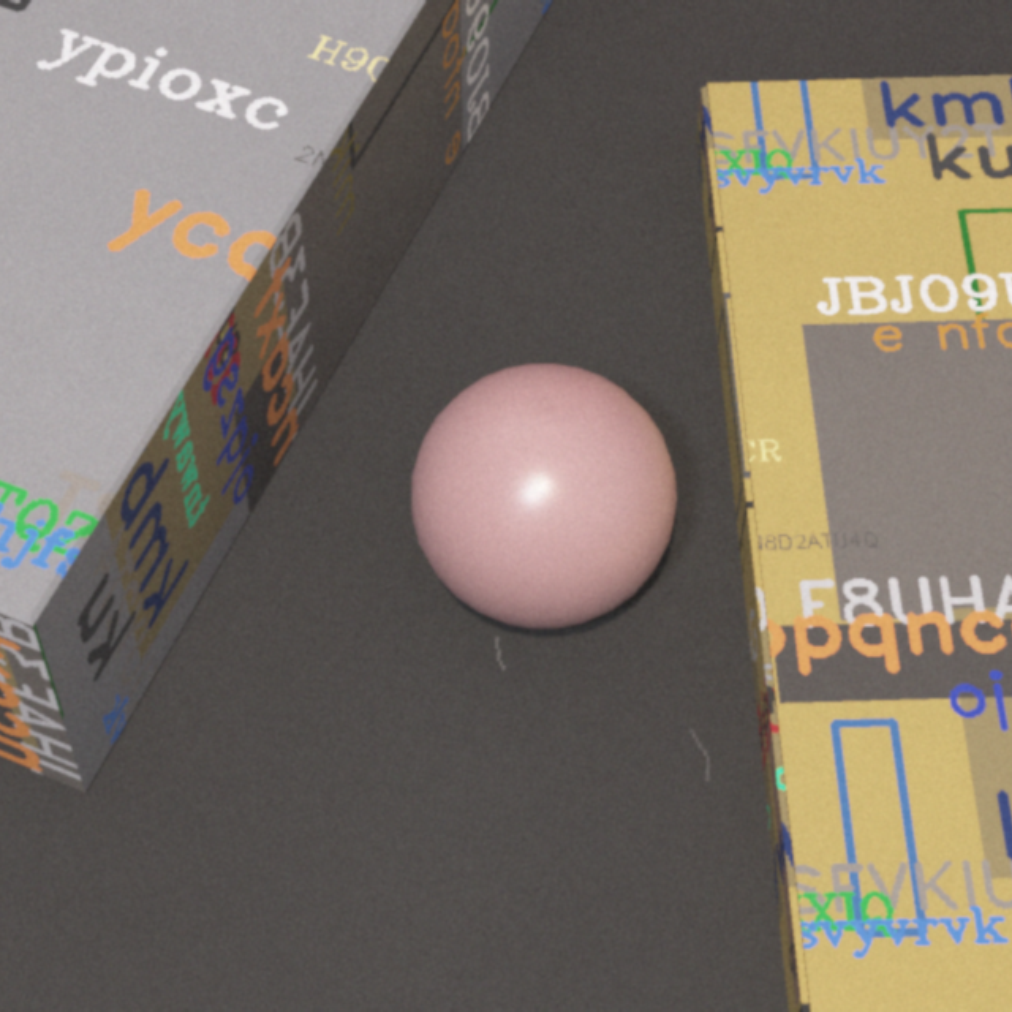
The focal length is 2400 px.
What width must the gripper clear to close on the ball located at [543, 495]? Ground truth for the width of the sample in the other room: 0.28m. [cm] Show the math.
Distance ≈ 35.2 cm
Opposite edges: (450, 589), (636, 404)
Size in pixels = √((636 − 450)² + (589 − 404)²) = 262 px
Physical size = distance × size in pixels ÷ focal length = 35.2 × 262 ÷ 2400 = 3.8 cm
